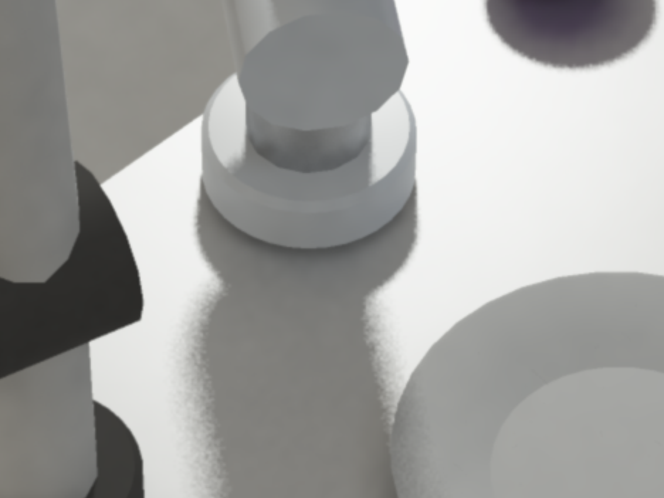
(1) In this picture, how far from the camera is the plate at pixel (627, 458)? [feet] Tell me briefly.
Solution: 6.6ft.
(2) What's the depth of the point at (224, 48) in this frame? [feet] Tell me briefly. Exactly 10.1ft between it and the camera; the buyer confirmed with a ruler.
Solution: The depth is 10.1ft.
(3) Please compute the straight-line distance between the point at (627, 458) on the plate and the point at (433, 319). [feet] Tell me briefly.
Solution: 0.4ft
